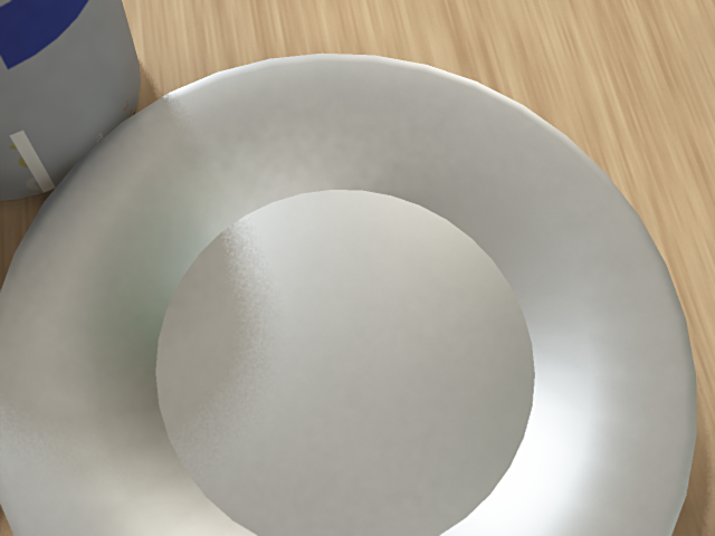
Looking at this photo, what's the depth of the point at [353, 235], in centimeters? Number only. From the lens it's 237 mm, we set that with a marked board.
23.7
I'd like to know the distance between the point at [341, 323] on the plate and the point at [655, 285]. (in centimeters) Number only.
8.9
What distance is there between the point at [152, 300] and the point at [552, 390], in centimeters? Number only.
11.4
